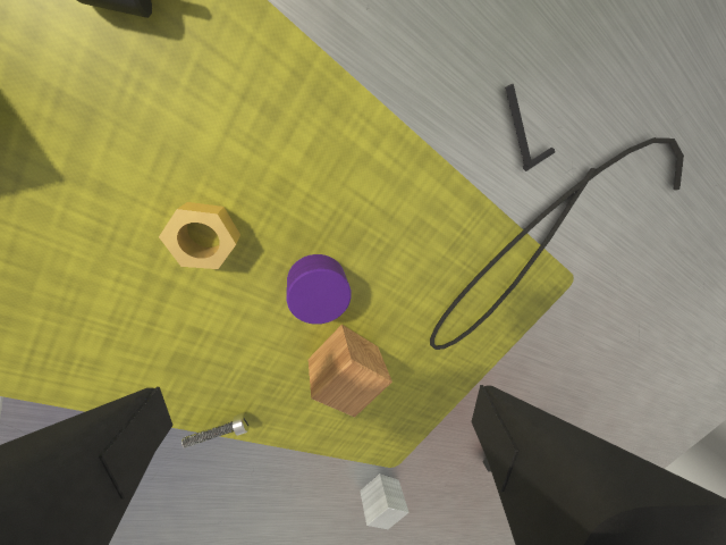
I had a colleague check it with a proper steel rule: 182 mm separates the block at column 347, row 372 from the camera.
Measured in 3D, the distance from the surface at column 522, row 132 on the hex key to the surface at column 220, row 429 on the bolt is 301 mm.
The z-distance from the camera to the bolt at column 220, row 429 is 220 mm.
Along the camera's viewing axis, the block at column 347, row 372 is 182 mm out.
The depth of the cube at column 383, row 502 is 294 mm.
